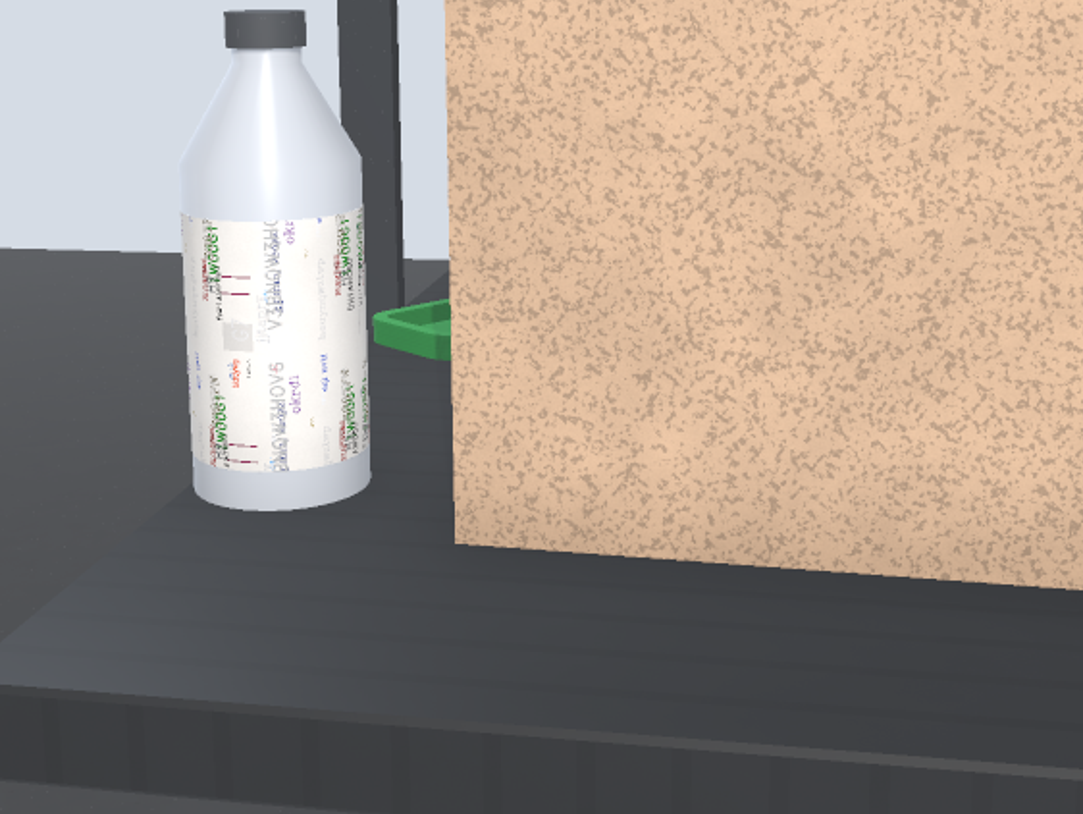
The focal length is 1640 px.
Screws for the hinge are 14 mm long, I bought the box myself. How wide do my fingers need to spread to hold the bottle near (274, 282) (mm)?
66 mm
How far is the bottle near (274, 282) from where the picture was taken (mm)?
593 mm
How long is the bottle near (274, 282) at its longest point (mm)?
184 mm
